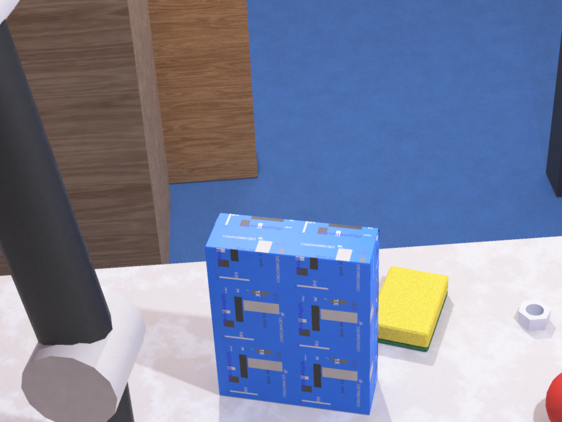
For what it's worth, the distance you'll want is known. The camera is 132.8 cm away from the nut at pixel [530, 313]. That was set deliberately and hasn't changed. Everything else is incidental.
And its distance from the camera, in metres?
1.328
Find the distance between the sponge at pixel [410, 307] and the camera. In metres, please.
1.307
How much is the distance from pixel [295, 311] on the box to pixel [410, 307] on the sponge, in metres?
0.207
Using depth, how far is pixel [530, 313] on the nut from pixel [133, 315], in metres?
0.501
